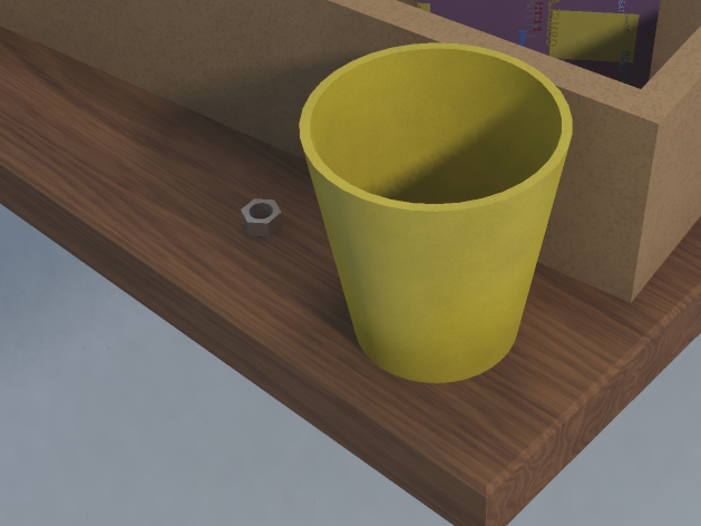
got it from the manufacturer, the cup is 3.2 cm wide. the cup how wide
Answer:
3.2 cm
